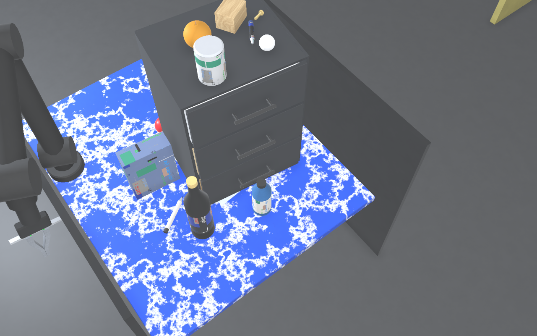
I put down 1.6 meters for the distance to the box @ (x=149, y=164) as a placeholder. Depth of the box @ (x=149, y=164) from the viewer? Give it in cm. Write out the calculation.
Real span ≈ 16.1 cm
Opposite edges: (125, 176), (173, 154)
Span in the image = sqrt((173 - 125)^2 + (176 - 154)^2) = 53 px
Focal length ≈ 520 px
Depth = focal length * real span / span in the image = 520 * 16.1 / 53 = 158.0 cm
